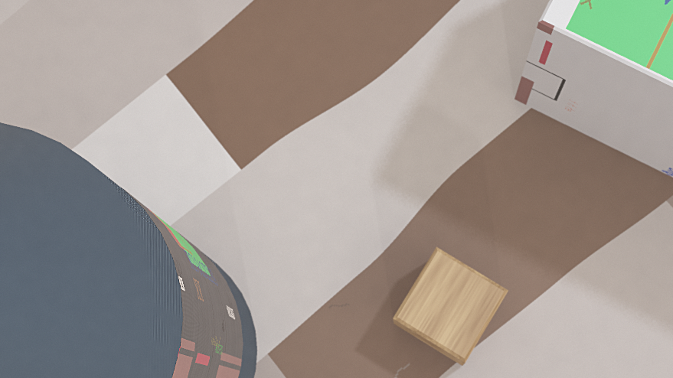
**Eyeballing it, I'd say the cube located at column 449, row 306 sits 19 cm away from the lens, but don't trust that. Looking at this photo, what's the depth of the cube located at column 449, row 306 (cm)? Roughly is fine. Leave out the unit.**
43

